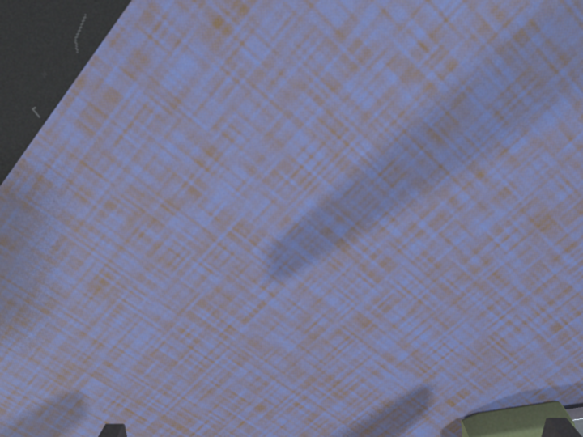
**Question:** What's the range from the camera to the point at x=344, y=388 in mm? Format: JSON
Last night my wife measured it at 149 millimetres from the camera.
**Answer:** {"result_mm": 149}

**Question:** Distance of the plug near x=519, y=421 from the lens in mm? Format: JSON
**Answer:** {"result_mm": 148}

